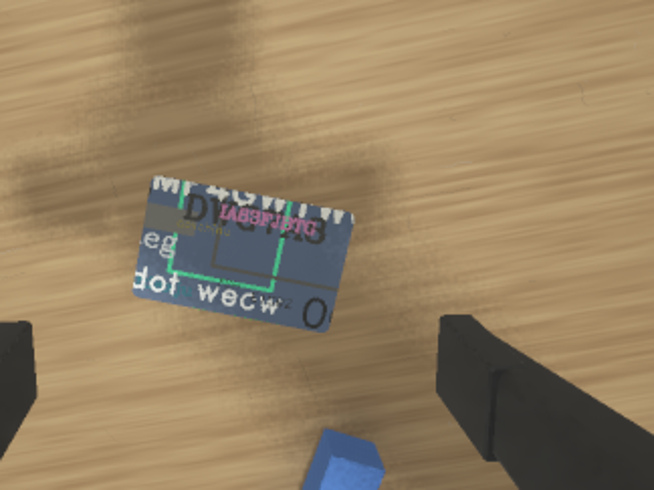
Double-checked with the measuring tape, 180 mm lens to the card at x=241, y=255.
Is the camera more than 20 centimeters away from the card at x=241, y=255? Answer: no
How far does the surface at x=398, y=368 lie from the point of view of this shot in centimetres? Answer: 20.1 centimeters
